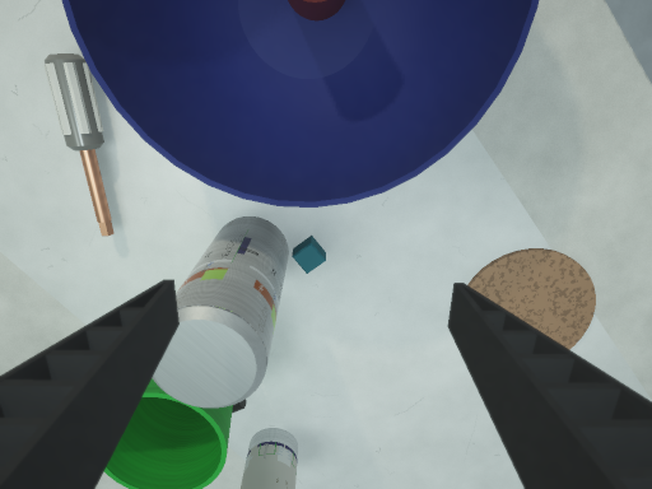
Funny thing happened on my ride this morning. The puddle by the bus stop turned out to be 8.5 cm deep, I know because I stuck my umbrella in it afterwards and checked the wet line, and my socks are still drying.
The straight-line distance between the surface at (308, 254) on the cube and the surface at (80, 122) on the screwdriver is 16 cm.
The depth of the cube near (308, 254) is 28.9 cm.
